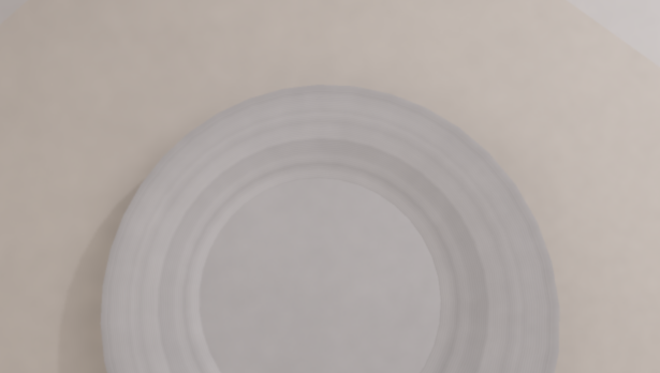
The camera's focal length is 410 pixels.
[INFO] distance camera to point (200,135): 226 millimeters
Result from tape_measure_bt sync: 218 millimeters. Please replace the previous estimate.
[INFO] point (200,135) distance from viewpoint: 218 millimeters
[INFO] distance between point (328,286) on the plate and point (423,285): 47 millimeters
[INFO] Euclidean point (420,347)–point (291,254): 79 millimeters
